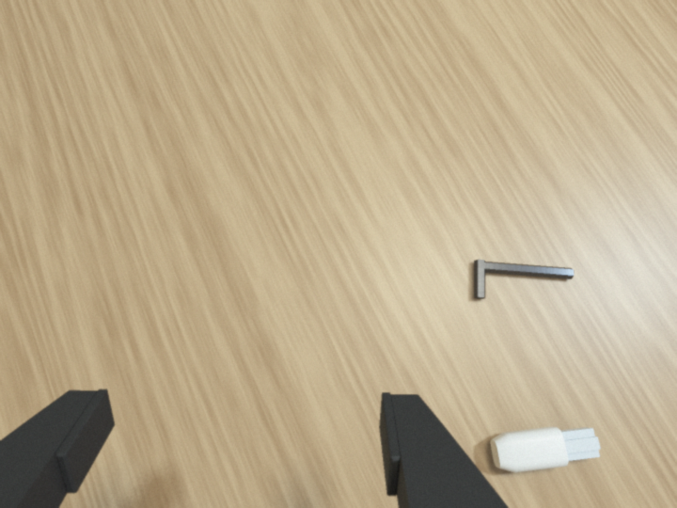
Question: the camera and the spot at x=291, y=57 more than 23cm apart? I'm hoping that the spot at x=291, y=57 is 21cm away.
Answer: yep

